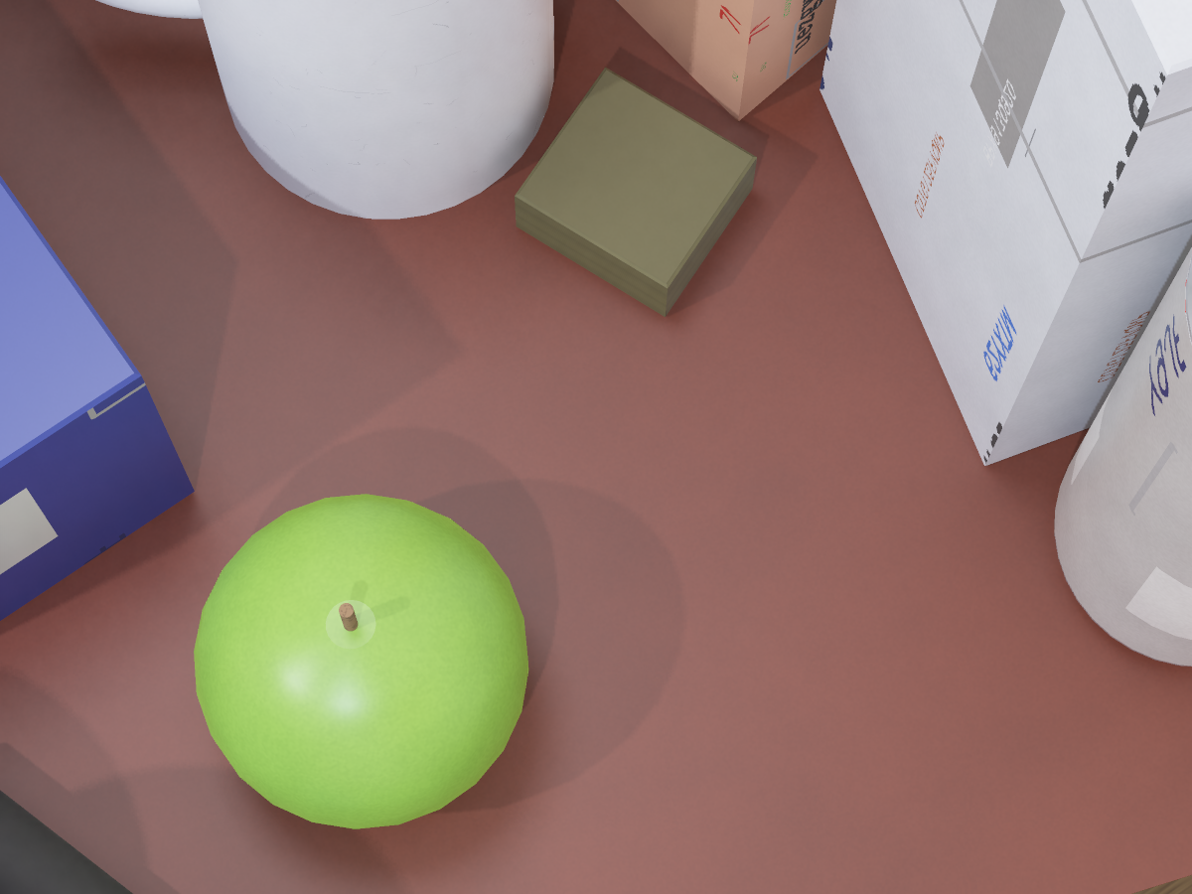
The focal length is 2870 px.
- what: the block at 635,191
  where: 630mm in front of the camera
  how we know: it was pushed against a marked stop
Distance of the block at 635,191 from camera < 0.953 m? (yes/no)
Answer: Yes
